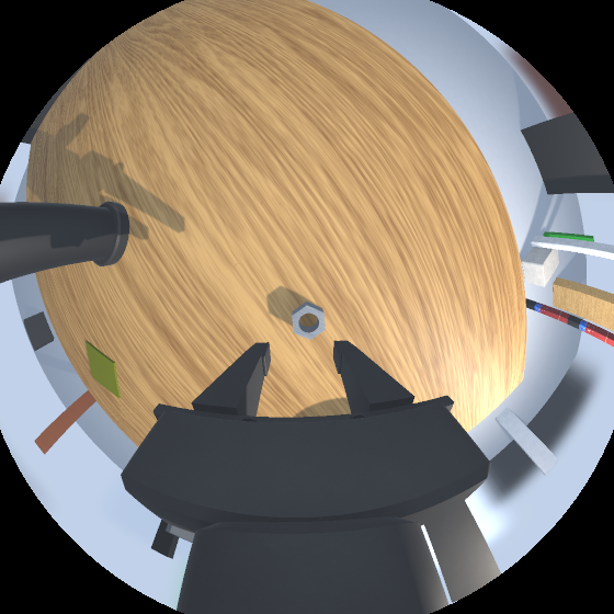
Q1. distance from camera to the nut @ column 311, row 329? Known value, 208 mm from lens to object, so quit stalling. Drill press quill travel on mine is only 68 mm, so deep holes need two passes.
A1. 208 mm

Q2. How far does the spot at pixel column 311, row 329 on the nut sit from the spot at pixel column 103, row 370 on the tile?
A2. 380 mm

